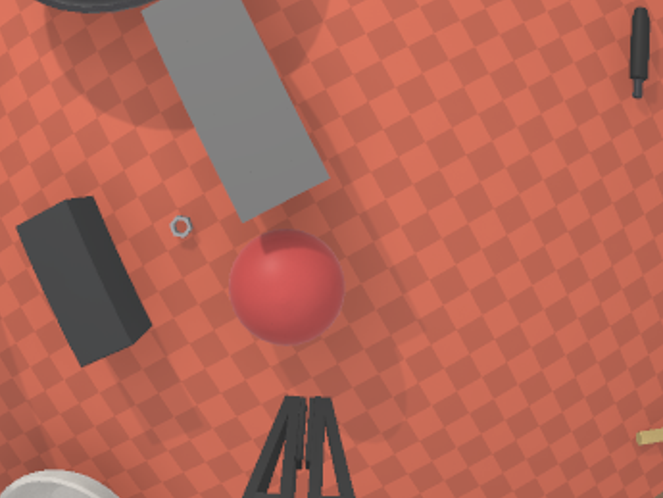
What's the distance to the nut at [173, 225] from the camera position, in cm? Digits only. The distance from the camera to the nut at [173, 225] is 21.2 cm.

21.2

